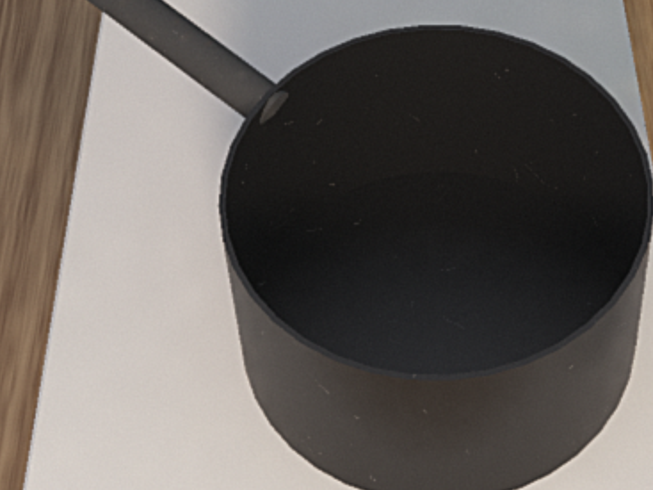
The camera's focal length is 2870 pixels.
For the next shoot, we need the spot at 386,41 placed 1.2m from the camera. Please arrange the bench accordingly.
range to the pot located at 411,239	1.43m.
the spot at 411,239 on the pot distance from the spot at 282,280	0.07m.
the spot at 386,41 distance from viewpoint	1.37m.
